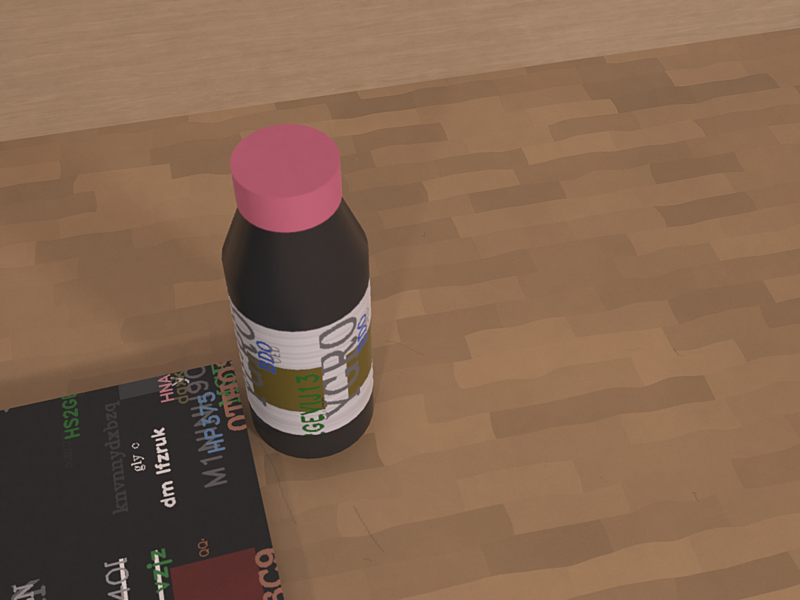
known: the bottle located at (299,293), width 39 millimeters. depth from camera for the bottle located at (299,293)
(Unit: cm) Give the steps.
Actual size = 3.9 cm (as stated)
Endpoints: (230, 303), (369, 278)
Size in the image = sqrt((369 - 230)**2 + (303 - 278)**2) = 141 px
Focal length ~ 1030 px
Distance from the camera = focal length * actual size / size in the image = 1030 * 3.9 / 141 = 28.5 cm
